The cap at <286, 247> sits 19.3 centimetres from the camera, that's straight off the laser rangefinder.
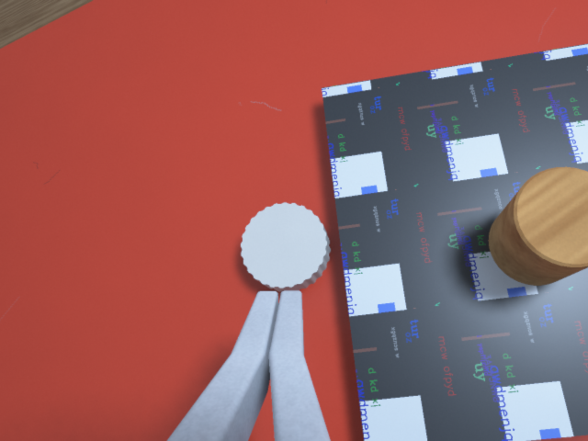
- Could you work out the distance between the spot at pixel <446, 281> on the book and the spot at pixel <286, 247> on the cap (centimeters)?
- ~6.7 centimetres
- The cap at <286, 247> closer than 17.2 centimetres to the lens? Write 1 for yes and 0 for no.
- 0
